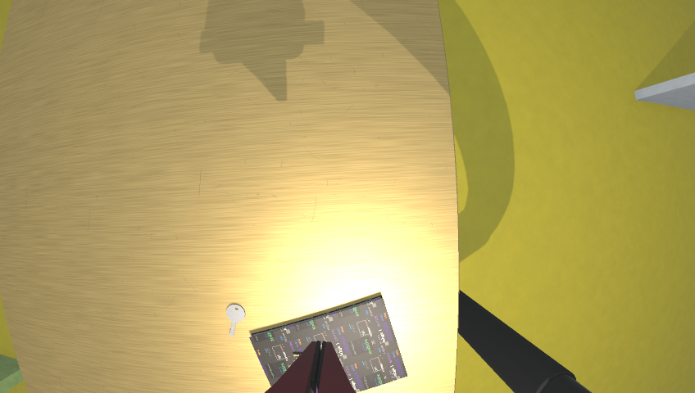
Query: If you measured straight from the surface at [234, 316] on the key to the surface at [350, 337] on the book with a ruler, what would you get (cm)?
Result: 15 cm
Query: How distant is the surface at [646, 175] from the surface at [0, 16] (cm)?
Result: 372.9 cm
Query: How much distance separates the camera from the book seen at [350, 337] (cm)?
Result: 42 cm
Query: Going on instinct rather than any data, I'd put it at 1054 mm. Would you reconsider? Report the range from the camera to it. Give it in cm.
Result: 42 cm
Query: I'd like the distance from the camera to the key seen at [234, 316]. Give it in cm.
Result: 42 cm
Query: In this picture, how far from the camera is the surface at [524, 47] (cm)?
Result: 132.9 cm
